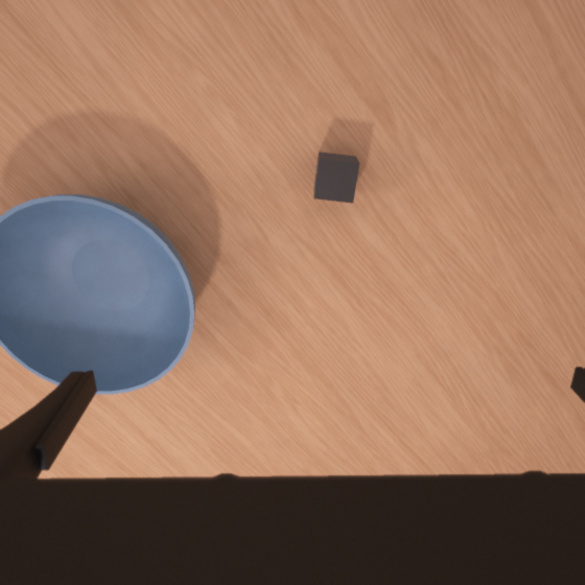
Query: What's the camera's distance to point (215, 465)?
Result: 18.8 inches
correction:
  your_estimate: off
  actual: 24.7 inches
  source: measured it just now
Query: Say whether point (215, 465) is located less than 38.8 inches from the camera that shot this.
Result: Yes
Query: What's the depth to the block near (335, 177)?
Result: 17 inches
